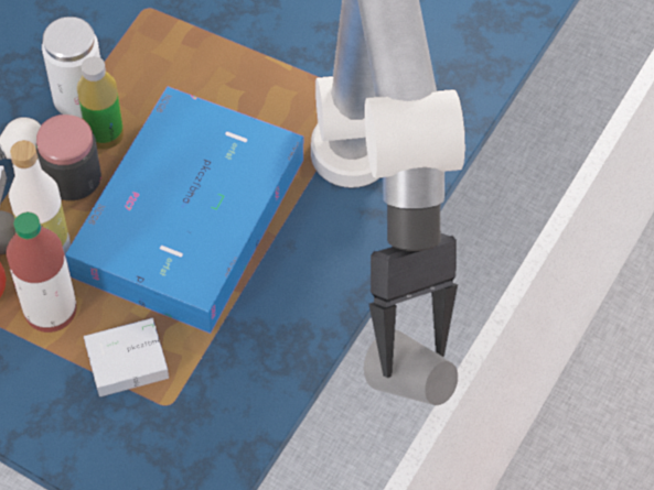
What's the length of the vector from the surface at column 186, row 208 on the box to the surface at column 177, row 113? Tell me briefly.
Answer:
I get 15 cm.
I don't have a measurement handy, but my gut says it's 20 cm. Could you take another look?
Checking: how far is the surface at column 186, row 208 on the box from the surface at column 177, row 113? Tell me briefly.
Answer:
Straight line: 15 cm.
